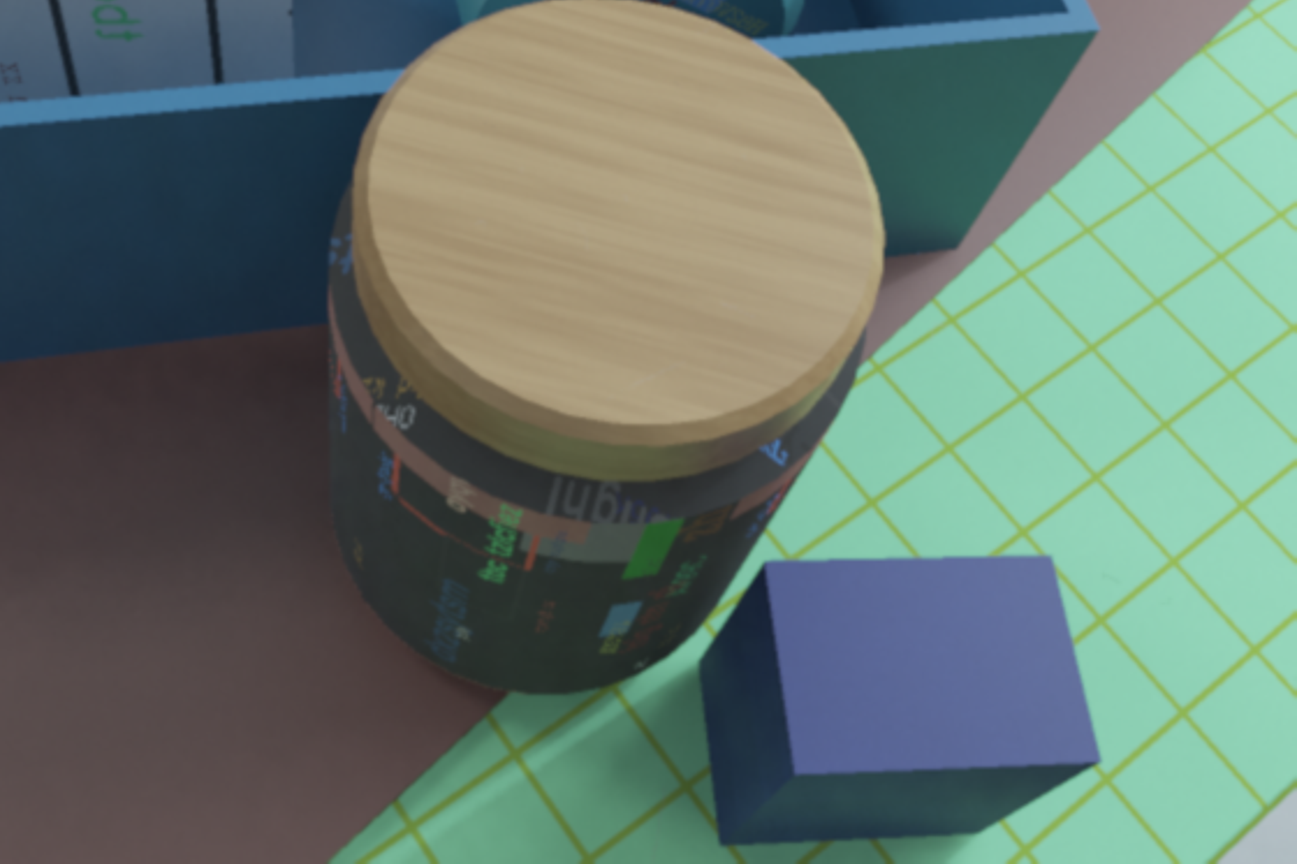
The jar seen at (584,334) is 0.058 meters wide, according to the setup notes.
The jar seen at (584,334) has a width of 0.058 meters.
